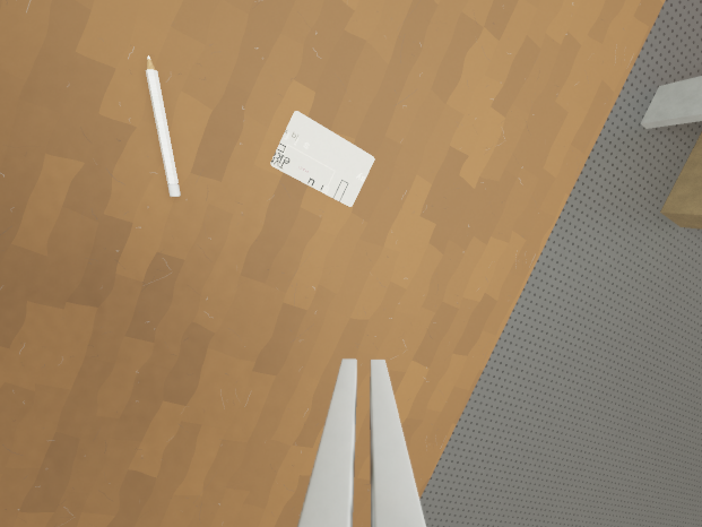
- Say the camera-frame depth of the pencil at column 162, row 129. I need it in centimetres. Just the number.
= 28.1
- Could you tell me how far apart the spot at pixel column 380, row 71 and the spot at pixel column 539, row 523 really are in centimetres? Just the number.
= 249.1
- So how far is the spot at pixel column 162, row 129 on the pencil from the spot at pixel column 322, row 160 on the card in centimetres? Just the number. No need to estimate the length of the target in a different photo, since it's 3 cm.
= 13.2
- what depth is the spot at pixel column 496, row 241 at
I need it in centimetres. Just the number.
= 39.7
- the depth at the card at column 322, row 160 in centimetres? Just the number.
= 32.5
